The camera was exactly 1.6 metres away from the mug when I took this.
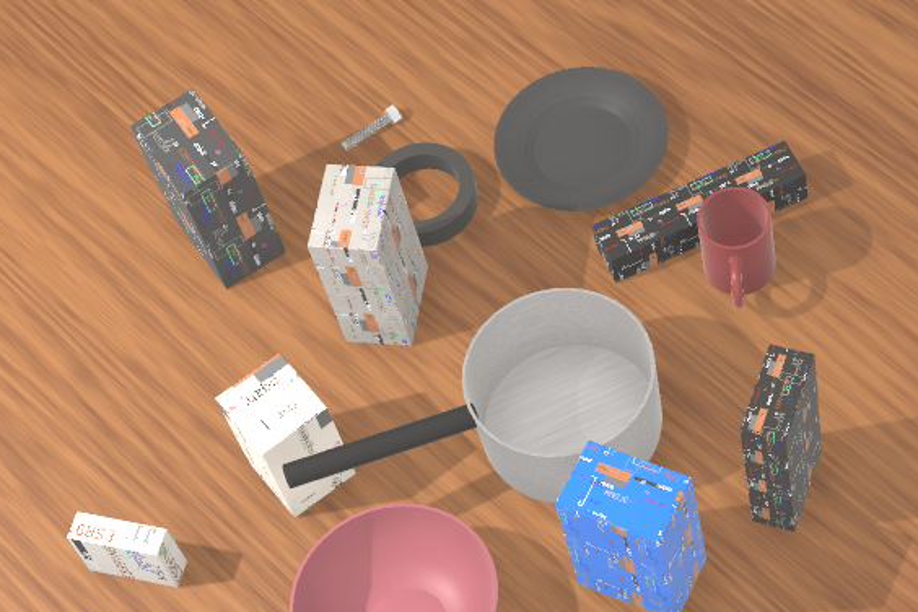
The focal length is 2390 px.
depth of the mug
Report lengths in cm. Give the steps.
Depth = 160.0 cm (as stated)
No estimate is needed, so the answer is 160.0 cm.
